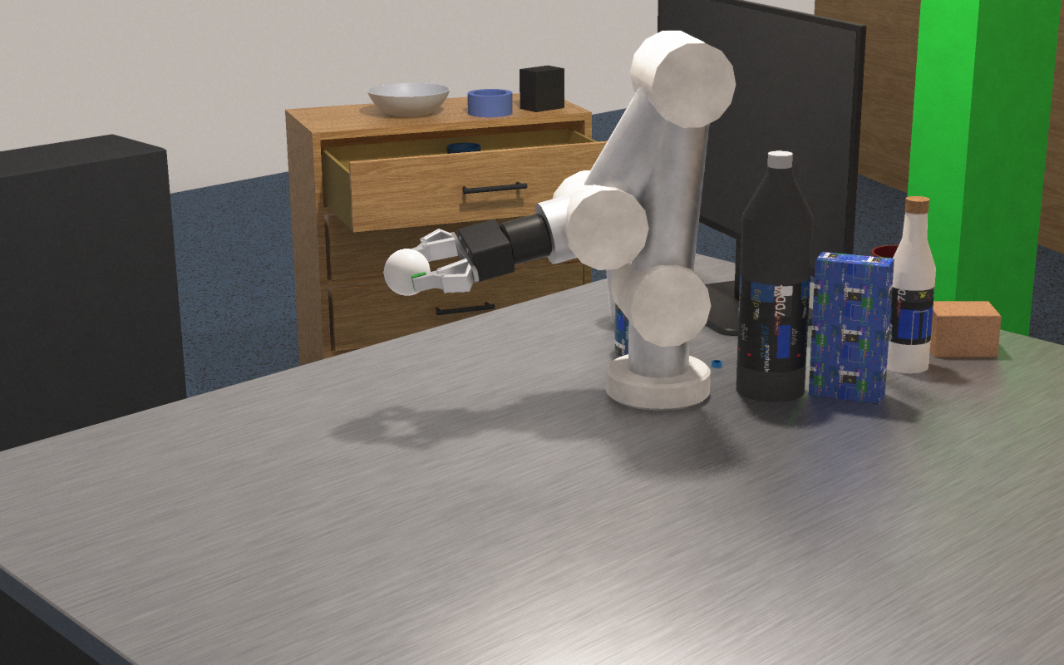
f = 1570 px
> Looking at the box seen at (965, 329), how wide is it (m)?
0.09
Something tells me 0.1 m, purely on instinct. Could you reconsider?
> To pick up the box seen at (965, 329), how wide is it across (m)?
0.09
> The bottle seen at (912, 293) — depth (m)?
2.05
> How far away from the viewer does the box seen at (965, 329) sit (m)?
2.13
